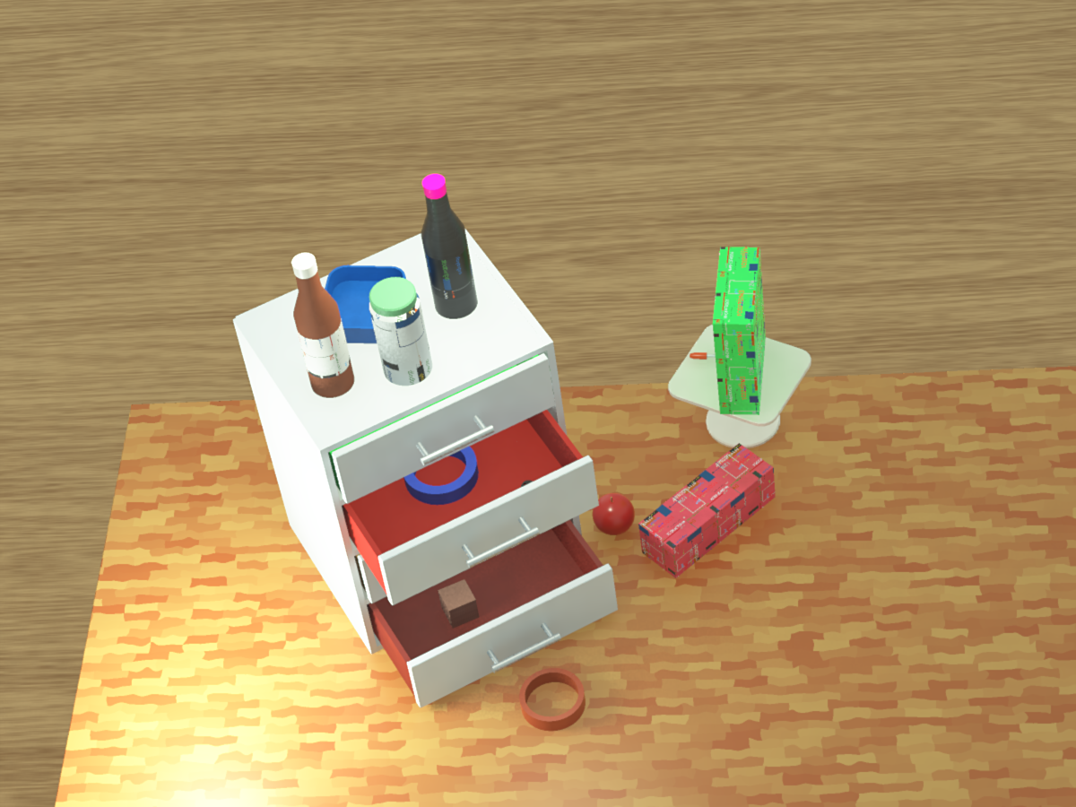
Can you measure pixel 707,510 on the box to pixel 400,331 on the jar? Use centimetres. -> I'd say 62 cm.
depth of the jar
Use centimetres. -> 348 cm, roughly.
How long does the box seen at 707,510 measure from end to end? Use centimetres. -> About 22 cm.
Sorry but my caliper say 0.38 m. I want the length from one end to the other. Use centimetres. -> It's 38 cm long.
